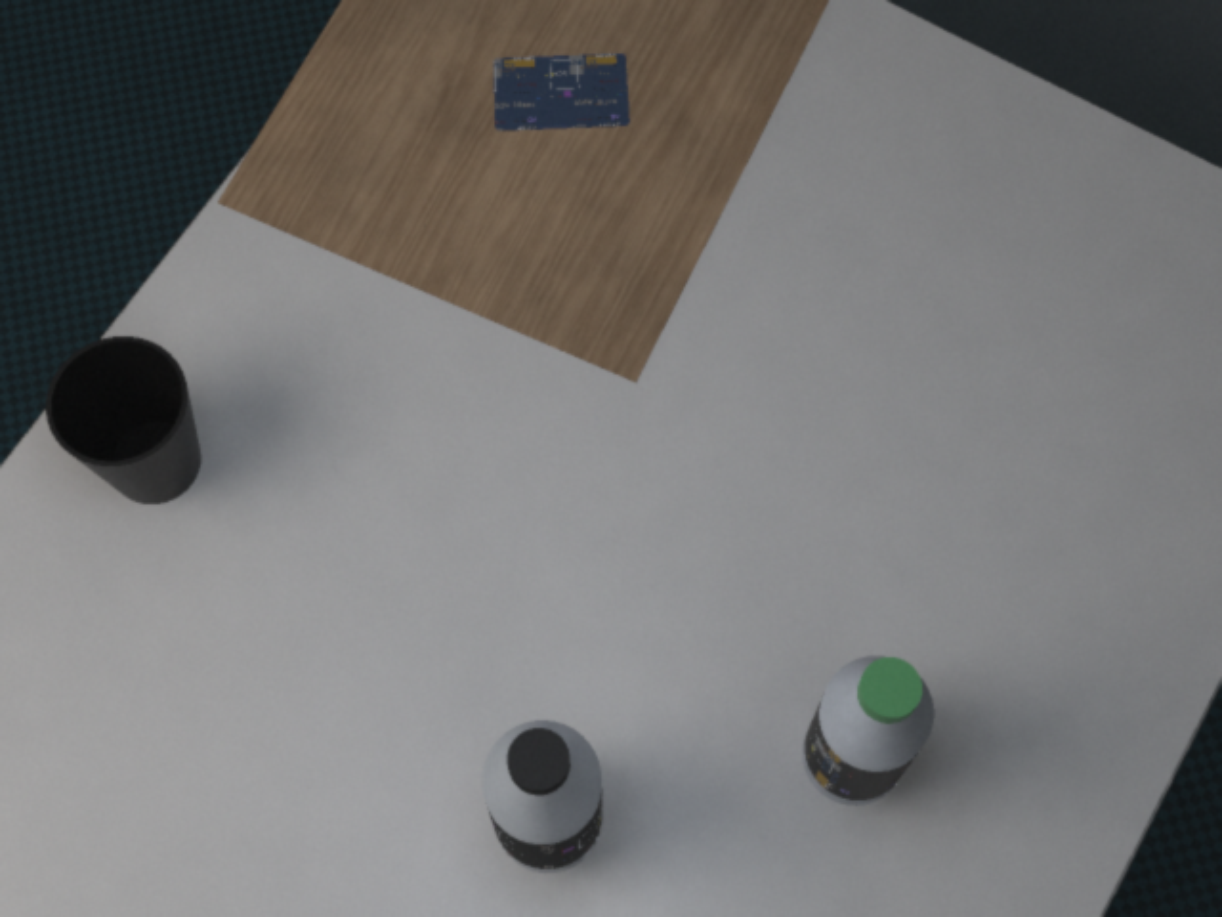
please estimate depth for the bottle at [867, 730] Approx. 918 mm.
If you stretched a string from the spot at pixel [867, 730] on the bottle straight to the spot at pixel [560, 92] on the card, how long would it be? Approx. 488 mm.
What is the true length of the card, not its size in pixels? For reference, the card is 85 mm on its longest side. 85 mm.
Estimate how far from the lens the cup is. Approx. 1103 mm.
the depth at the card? Approx. 1203 mm.
